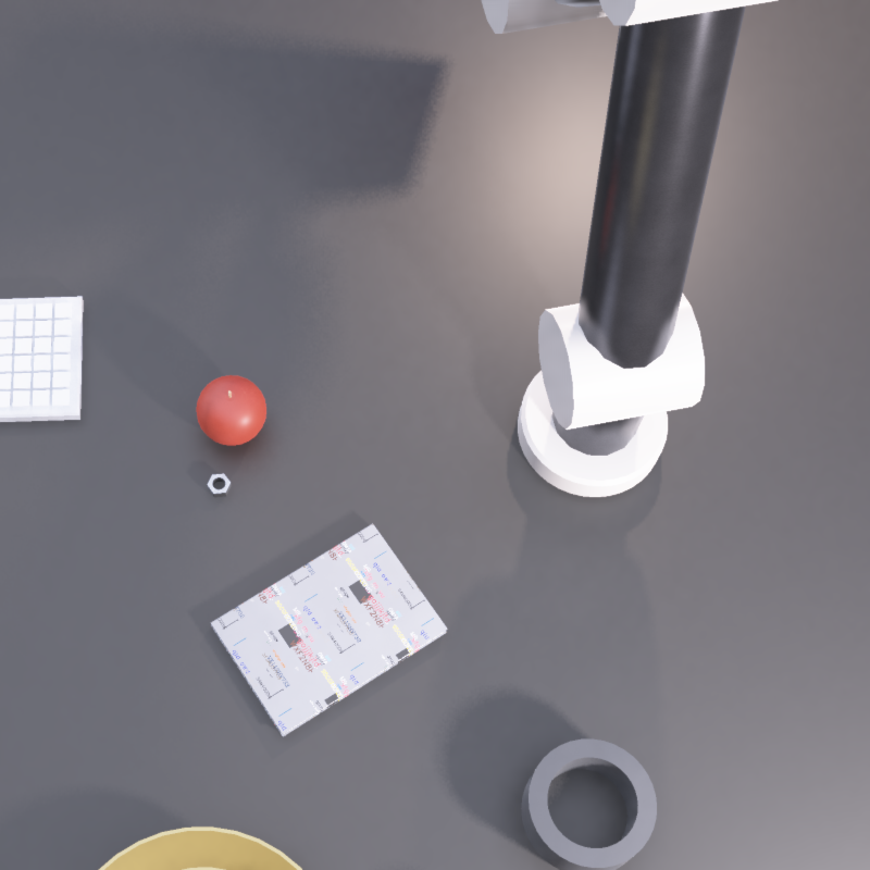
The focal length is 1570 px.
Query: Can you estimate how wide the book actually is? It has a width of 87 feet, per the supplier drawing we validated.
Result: Roughly 0.4 feet. The 87 feet figure must have the wrong number or unit.
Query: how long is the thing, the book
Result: 0.6 feet
